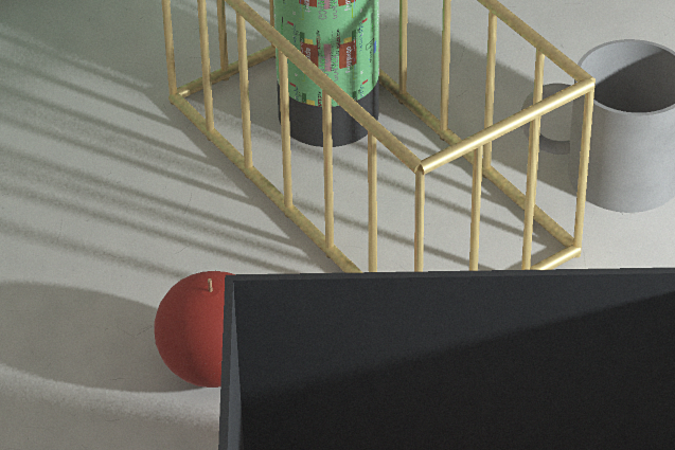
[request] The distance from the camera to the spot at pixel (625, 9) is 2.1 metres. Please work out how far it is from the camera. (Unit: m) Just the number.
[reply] 2.1
